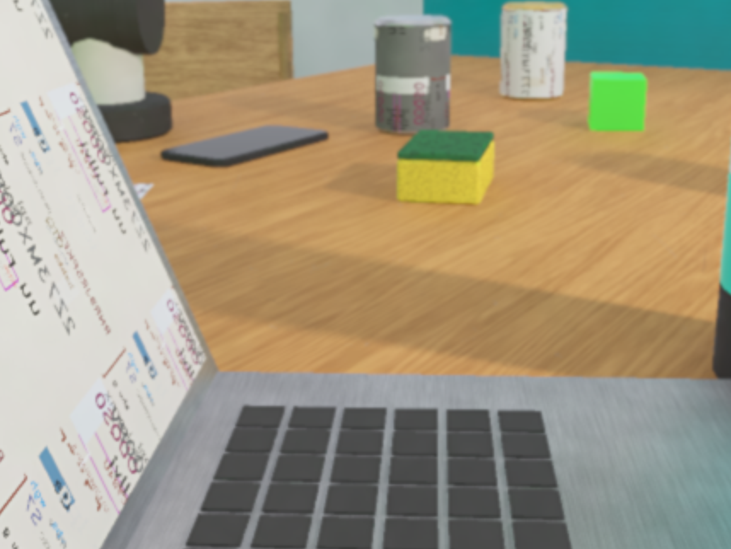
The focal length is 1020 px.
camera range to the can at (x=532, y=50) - 45.9 in
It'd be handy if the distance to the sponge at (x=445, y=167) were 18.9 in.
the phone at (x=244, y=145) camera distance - 35.5 in
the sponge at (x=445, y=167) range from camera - 28.2 in
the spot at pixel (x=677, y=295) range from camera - 21.1 in
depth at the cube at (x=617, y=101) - 38.8 in
